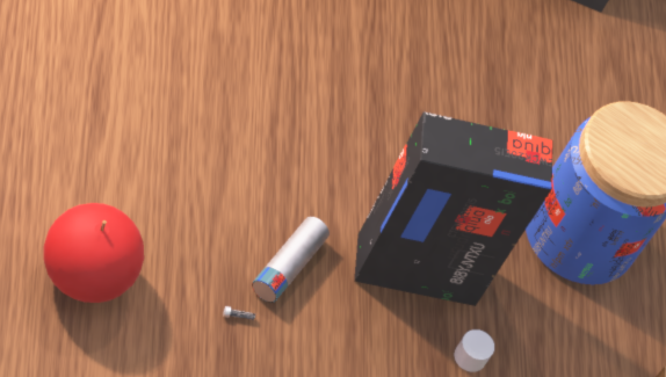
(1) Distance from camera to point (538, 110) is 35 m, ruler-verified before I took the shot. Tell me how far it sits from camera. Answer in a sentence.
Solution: About 1.7 m, going by the photo. Is 35 m a typo?
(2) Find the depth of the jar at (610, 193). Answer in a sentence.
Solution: That's 1.5 m.
